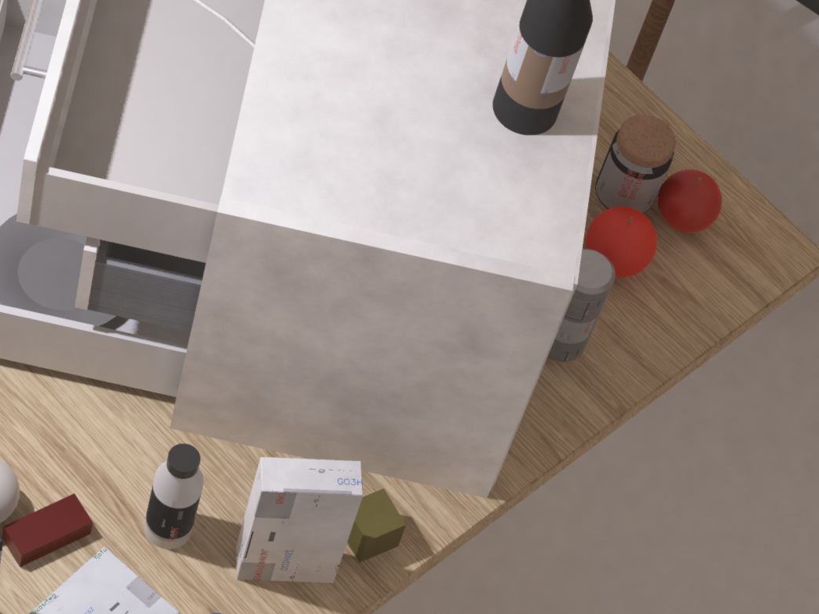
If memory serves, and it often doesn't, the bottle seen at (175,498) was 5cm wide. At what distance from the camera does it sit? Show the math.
Real size ≈ 4.5 cm
Endpoints: (151, 490), (198, 501)
Apparent size = √((198 - 151)² + (501 - 490)²) = 48 px
Focal length ≈ 2960 px
Depth = focal length · real size / apparent size = 2960 · 4.5 / 48 = 277.5 cm
